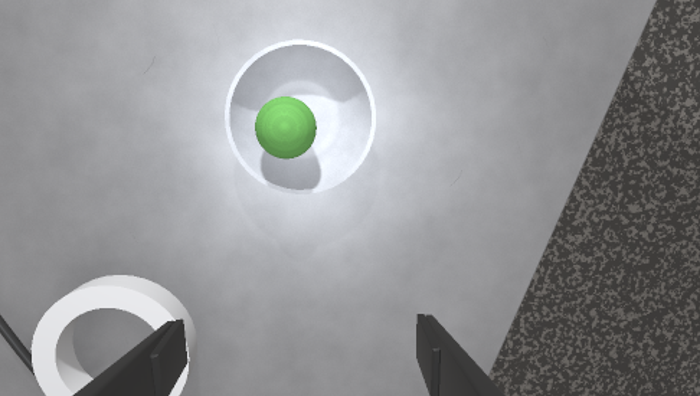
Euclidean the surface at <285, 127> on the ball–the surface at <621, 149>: 113.3 cm
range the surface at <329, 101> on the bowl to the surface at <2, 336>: 29.6 cm
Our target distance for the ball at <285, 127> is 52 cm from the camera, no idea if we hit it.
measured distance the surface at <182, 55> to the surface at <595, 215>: 114.5 cm
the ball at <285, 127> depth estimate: 27.3 cm
